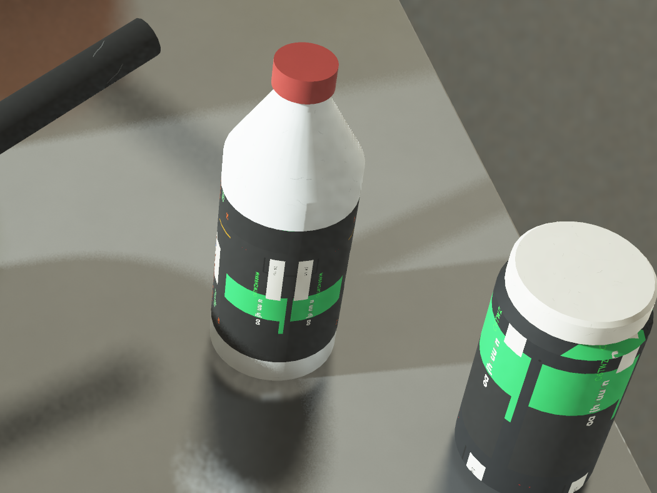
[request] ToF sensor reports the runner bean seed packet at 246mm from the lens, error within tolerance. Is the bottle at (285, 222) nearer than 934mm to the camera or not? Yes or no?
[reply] Yes
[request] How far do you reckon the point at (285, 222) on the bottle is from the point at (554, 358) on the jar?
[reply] 141mm
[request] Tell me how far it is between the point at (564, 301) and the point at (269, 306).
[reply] 157mm
